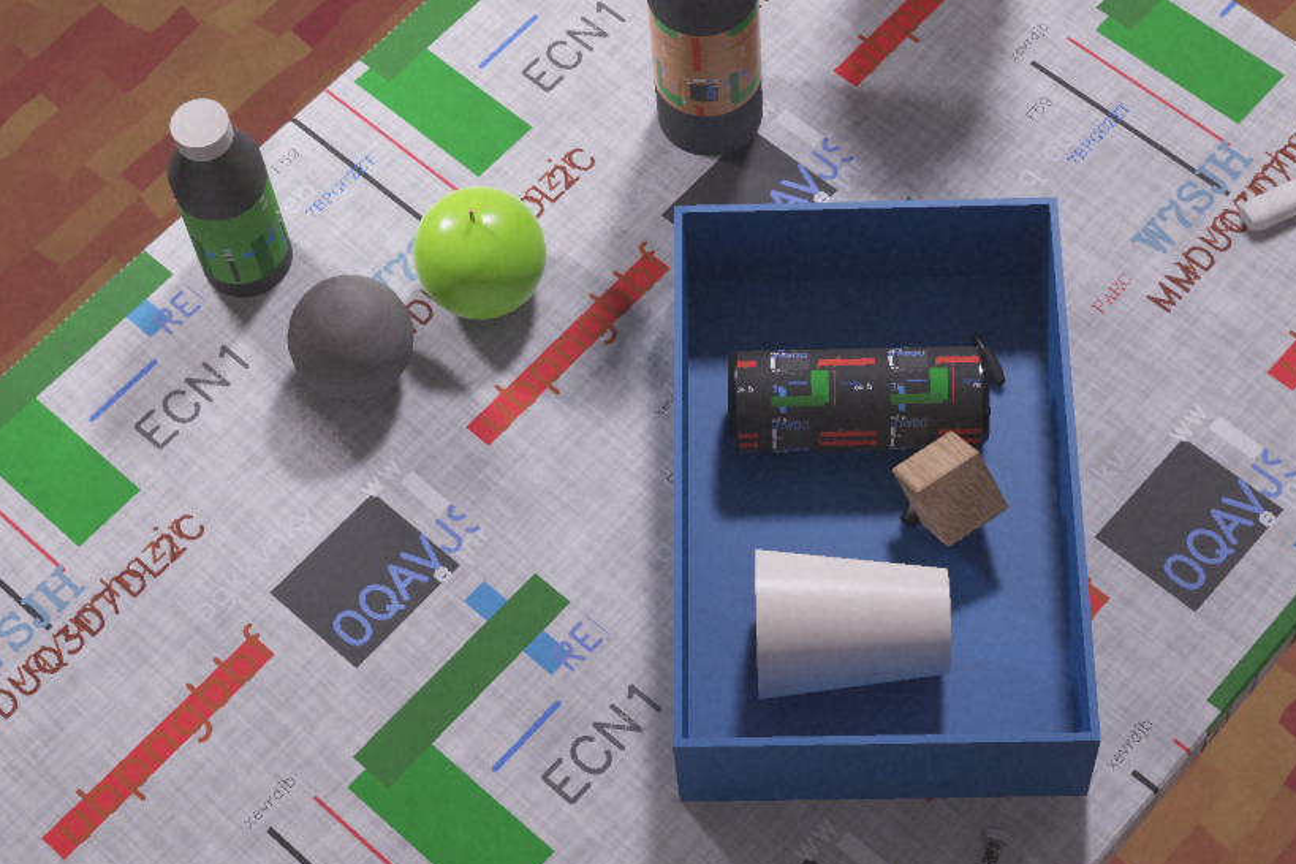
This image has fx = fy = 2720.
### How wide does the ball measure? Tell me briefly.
In reality, the ball is 6 centimeters wide.

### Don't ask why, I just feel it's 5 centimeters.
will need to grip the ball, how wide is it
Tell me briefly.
Measured across, the ball comes to 6 centimeters.

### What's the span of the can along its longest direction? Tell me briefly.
Along its longest axis, the can measures 13 centimeters.

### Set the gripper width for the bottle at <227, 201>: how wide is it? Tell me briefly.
The width across the bottle at <227, 201> works out to 5 centimeters.

